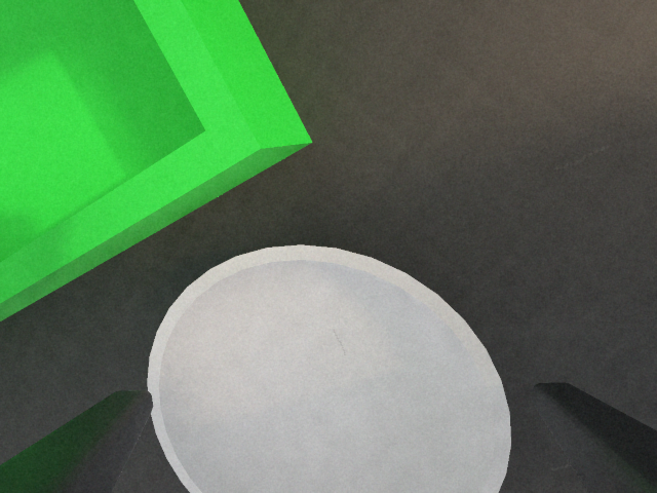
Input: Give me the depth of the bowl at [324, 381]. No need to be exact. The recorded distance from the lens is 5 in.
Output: 5 in
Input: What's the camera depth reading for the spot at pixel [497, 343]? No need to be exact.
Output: 5 in
